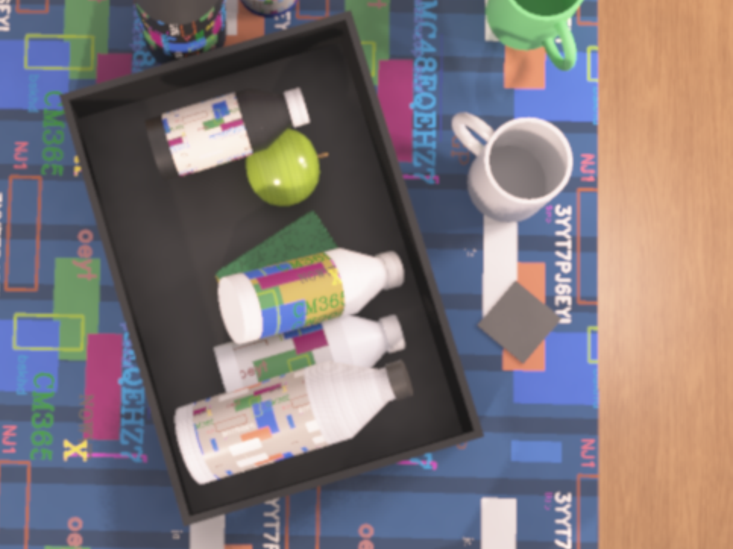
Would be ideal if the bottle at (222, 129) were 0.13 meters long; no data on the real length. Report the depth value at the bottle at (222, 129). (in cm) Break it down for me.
True span ≈ 13.2 cm
Opposite edges: (152, 150), (303, 105)
Span in the image = √((303 − 152)² + (150 − 105)²) = 158 px
Focal length ≈ 1510 px
Depth = focal length × true span / span in the image = 1510 × 13.2 / 158 = 126.2 cm
